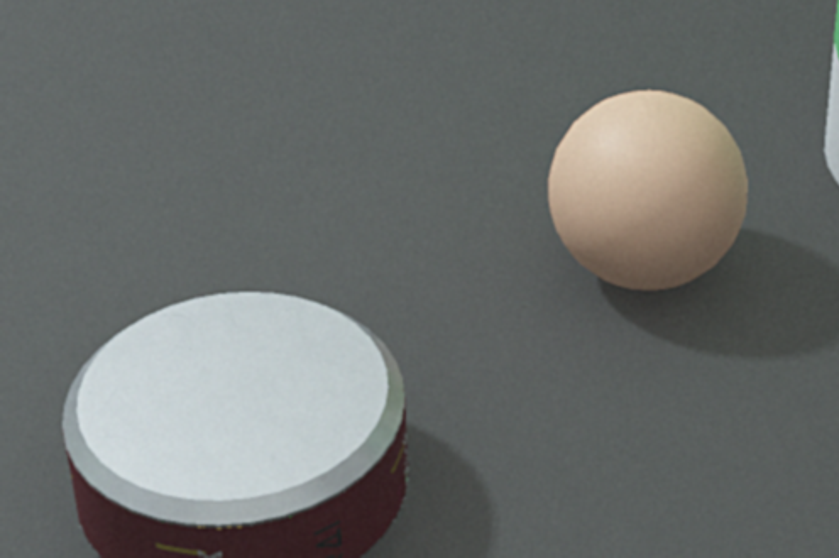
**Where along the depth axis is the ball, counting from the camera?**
597mm

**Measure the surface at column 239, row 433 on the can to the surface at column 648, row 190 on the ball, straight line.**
134mm

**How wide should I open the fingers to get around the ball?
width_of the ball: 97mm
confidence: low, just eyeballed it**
55mm

